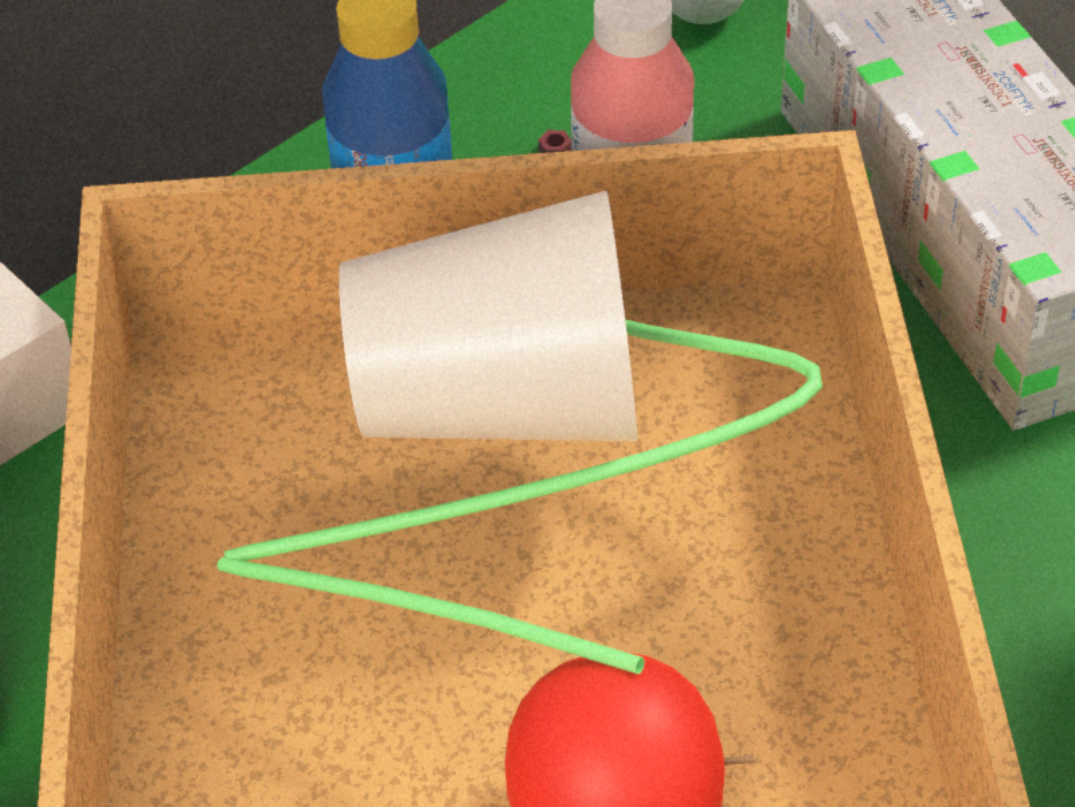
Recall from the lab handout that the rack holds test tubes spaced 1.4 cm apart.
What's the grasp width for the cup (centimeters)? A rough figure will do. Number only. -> 10
